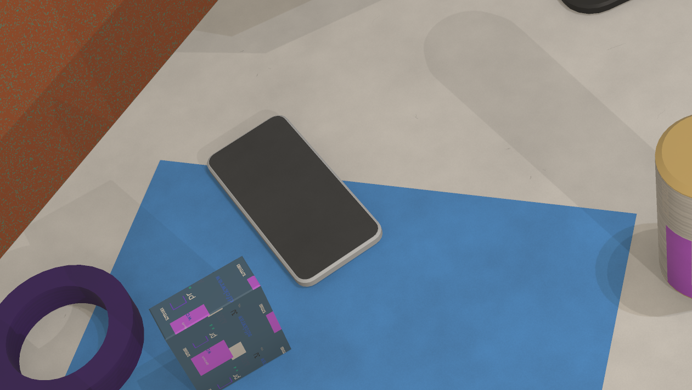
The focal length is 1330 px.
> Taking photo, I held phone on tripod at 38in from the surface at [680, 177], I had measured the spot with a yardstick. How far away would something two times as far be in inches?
76in
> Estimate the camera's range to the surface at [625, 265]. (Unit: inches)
43.5in
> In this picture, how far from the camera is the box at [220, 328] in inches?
41.6in
